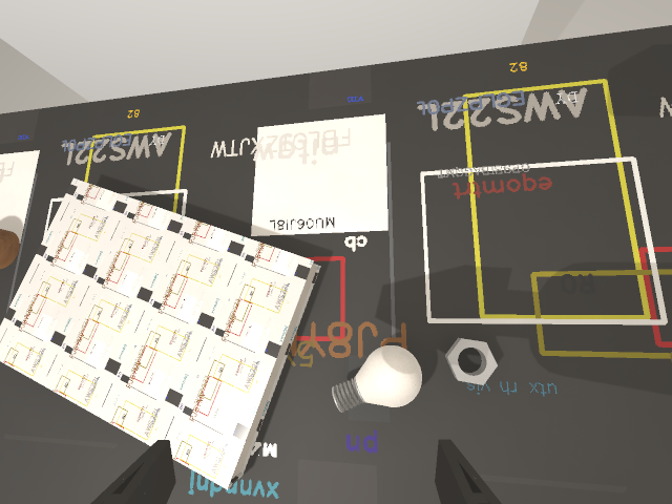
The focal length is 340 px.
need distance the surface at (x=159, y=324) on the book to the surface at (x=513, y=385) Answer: 0.245 metres
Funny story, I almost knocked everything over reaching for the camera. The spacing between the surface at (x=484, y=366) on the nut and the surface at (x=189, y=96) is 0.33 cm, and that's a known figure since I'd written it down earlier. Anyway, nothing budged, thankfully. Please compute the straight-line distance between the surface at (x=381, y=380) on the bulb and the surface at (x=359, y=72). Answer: 0.241 metres
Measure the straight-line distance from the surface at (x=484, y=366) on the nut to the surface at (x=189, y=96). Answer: I think there's been a mix-up: it looks like 0.33 metres, not 0.33 cm.
